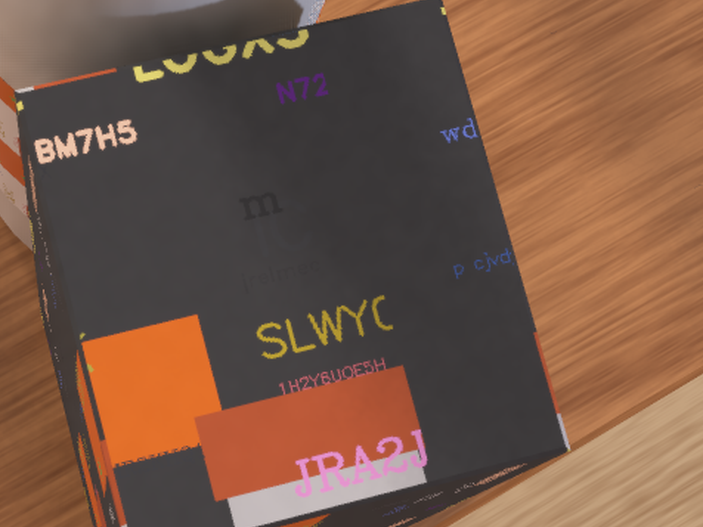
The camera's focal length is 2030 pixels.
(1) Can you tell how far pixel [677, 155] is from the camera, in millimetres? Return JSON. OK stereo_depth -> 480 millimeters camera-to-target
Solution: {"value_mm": 480}
